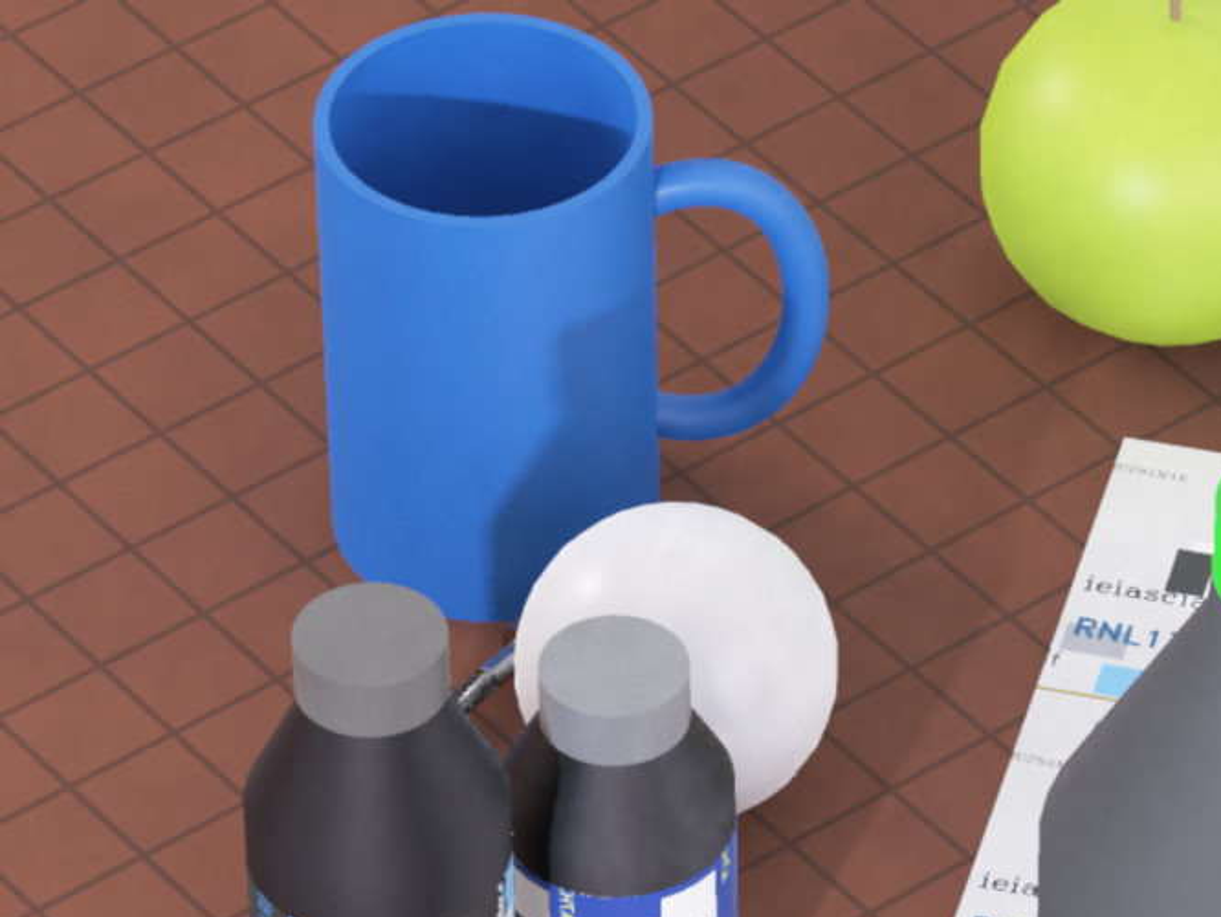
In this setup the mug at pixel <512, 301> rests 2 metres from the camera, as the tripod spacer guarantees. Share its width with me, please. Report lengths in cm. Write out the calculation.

Depth = 200.0 cm (as stated)
Edges: (323, 325), (828, 301)
Span in pixels = sqrt((828 - 323)**2 + (325 - 301)**2) = 506 px
Focal length ~ 10100 px
Physical span = depth * span in pixels / focal length = 200.0 * 506 / 10100 = 10.0 cm
